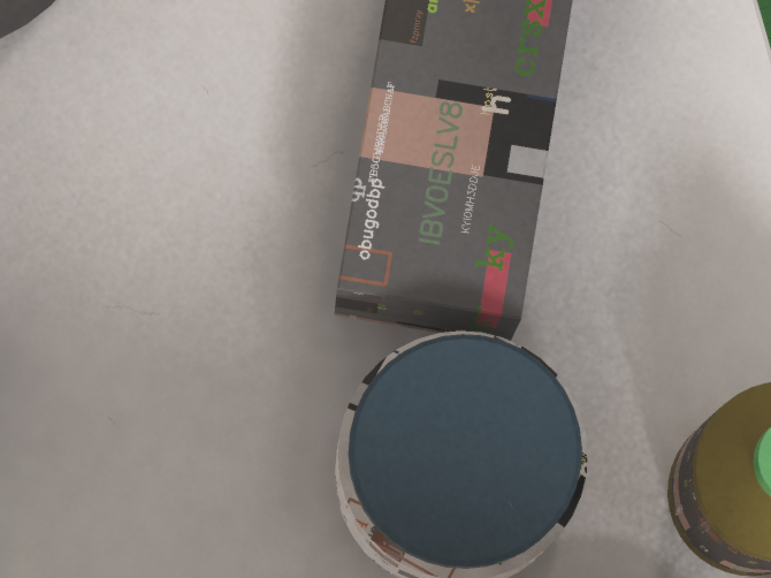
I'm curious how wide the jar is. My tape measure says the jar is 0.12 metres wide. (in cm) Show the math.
Actual span: about 12.0 cm (your figure)
Answer: 12.0 cm
